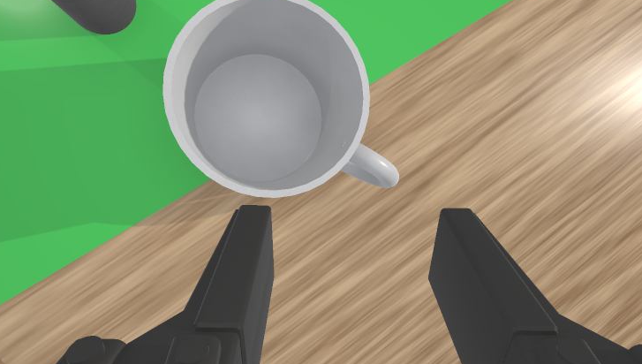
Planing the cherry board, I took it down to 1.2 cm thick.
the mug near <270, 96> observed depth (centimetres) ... 23
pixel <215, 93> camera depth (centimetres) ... 22
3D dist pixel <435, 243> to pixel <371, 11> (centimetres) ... 19
